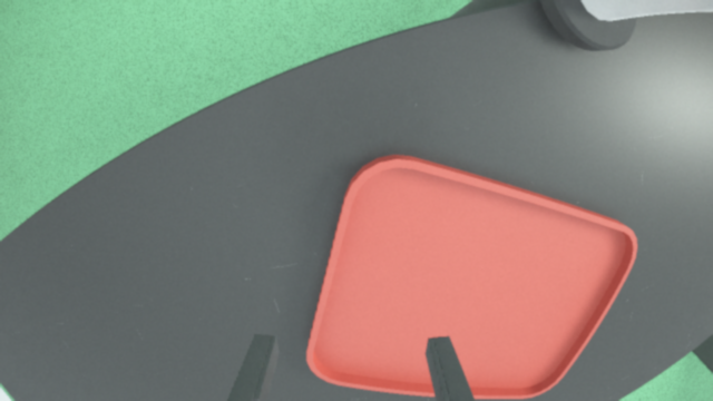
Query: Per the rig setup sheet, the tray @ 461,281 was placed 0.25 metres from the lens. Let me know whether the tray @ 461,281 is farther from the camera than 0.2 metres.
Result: Yep
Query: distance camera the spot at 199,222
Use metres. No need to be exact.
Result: 0.24 metres from the camera.
